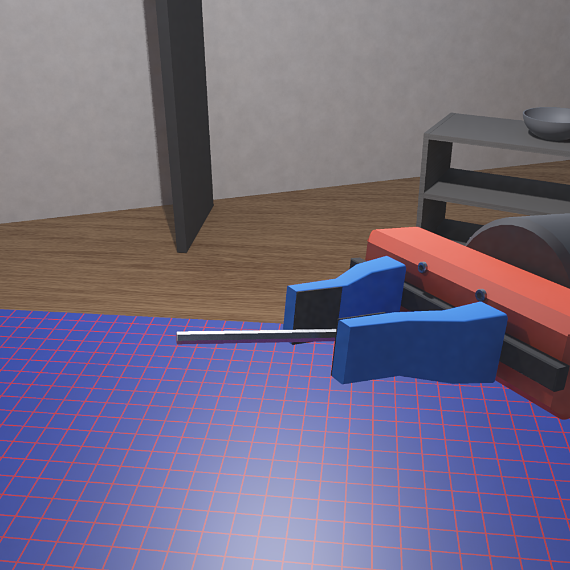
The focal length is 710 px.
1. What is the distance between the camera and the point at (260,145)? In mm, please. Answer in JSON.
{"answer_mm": 3114}
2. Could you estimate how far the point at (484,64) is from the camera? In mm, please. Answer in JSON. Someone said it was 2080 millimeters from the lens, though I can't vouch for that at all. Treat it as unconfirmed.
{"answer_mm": 3260}
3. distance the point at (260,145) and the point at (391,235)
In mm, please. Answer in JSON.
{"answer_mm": 2858}
